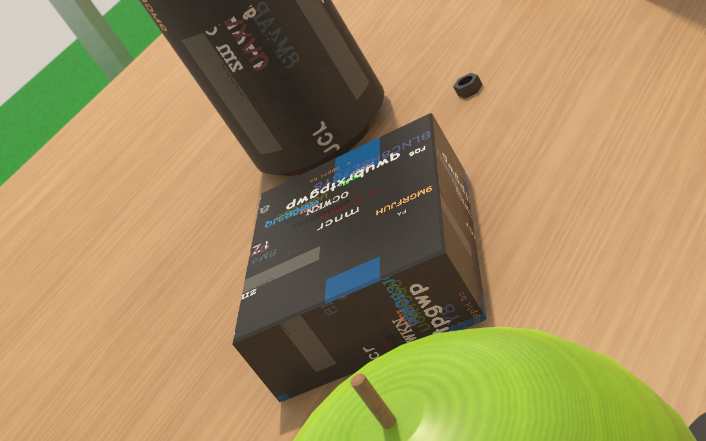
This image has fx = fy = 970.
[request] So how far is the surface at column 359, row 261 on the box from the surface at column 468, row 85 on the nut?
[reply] 133 millimetres.
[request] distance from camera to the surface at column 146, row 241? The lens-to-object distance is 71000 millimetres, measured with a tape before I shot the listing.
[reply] About 446 millimetres, going by the photo. Is 71000 millimetres a typo?
